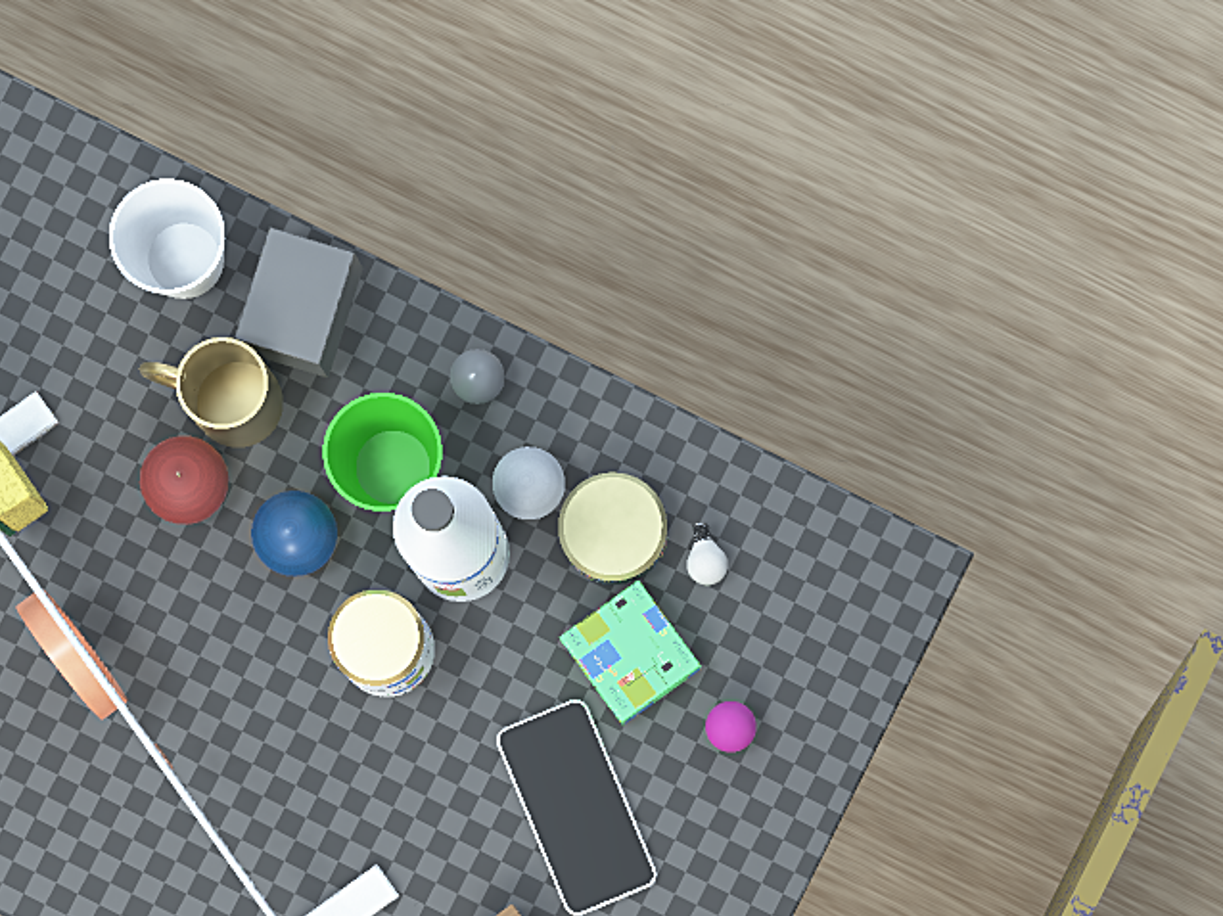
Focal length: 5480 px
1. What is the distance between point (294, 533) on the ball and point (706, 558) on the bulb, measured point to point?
approximately 0.32 meters
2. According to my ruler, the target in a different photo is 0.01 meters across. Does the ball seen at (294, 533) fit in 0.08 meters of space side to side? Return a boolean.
true
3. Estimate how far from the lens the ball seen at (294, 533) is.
approximately 4.24 meters
